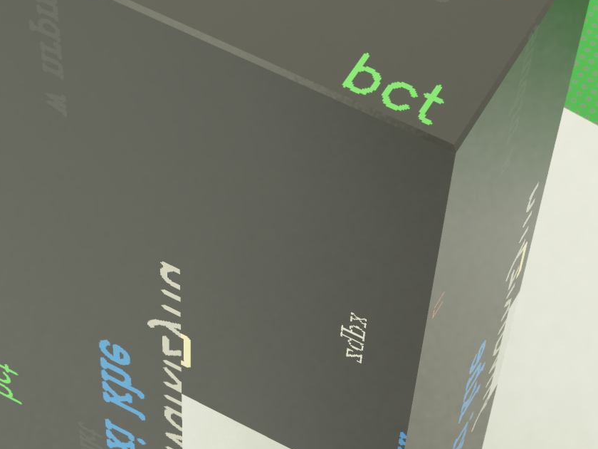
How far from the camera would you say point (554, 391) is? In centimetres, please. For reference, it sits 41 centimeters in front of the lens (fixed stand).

41 centimeters

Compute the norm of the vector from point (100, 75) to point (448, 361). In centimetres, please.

Around 7.3 centimeters

